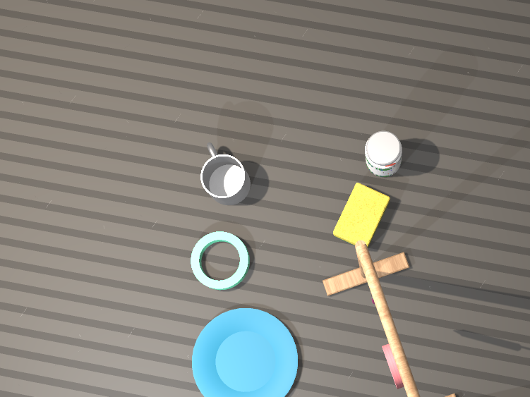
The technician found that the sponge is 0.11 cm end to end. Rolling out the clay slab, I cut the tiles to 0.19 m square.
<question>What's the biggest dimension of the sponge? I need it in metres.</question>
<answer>That 0.11 cm doesn't fit this picture. I'd estimate 0.11 m.</answer>
